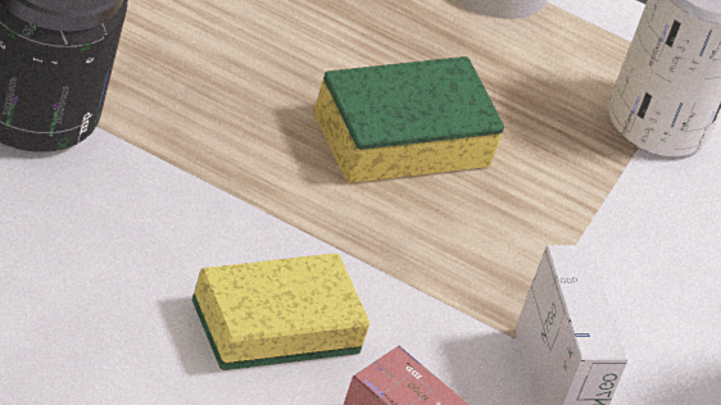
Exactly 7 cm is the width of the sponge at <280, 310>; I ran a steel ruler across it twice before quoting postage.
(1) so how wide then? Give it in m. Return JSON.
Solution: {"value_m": 0.07}
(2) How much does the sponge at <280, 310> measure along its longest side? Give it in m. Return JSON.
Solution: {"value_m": 0.11}
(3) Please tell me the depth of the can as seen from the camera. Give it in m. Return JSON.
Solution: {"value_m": 2.55}
